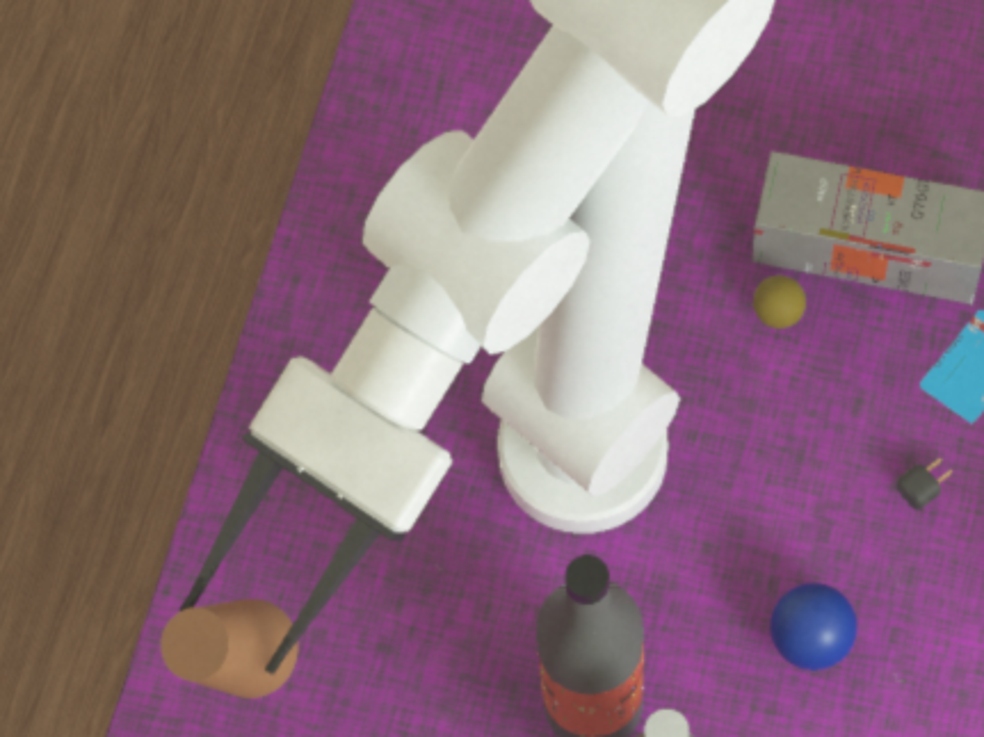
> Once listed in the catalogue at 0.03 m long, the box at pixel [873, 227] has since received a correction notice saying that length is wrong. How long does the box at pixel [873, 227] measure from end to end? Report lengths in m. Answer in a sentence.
Along its longest axis, the box at pixel [873, 227] measures 0.18 m.
